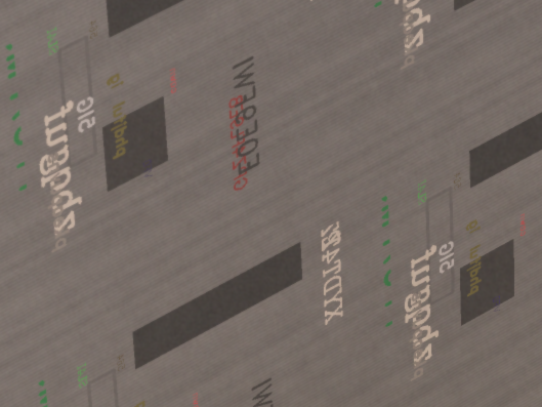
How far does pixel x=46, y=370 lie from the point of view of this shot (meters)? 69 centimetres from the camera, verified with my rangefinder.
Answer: 0.69 meters
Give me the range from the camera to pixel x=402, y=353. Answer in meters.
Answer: 0.738 meters
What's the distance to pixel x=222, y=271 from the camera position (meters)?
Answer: 0.702 meters
